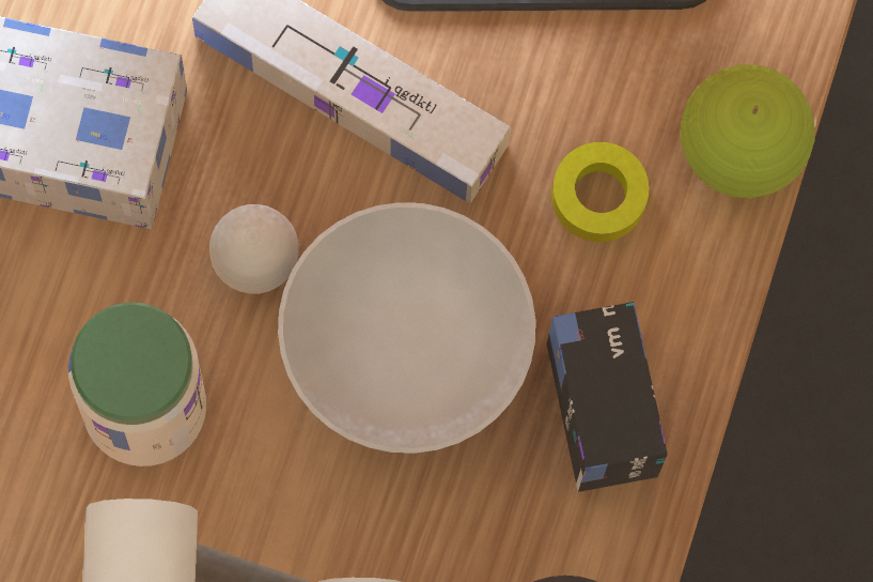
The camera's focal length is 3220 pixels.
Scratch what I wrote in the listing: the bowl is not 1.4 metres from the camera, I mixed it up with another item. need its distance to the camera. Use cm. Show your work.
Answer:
Physical size ≈ 15.2 cm
Edges: (278, 327), (534, 327)
Apparent size = 534 - 278 = 256 px
Depth = focal length × physical size / apparent size = 3220 × 15.2 / 256 = 191.2 cm
